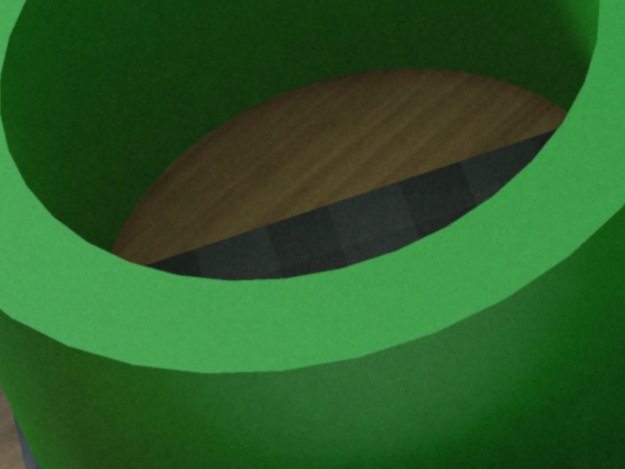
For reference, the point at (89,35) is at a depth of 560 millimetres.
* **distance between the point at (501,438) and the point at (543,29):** 101 millimetres
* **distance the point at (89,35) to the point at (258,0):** 39 millimetres
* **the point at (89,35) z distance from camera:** 560 millimetres
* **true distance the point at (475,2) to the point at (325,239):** 53 millimetres
